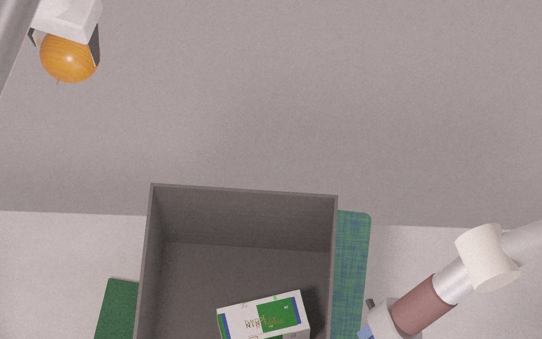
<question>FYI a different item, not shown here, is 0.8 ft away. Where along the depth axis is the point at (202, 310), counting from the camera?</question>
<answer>7.2 ft</answer>
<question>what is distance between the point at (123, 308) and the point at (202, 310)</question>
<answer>0.4 ft</answer>
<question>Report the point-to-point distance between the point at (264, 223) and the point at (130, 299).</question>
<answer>0.8 ft</answer>
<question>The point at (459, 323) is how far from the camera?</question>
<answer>7.1 ft</answer>
